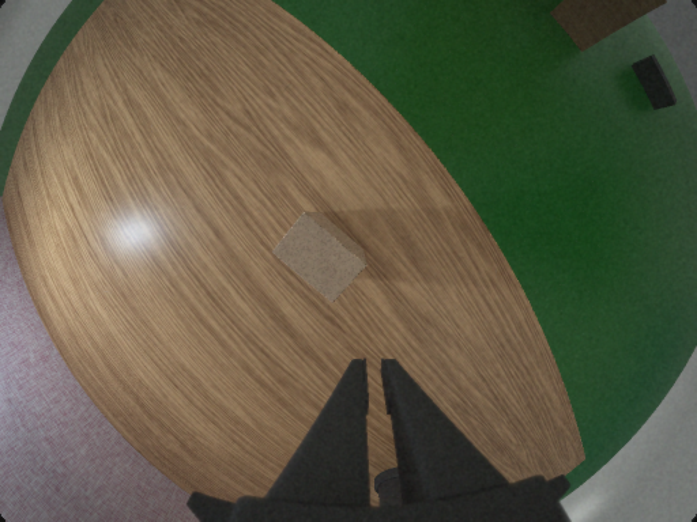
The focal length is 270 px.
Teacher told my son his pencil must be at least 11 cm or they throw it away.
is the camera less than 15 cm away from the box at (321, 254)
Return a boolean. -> False
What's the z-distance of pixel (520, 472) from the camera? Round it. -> 38 cm
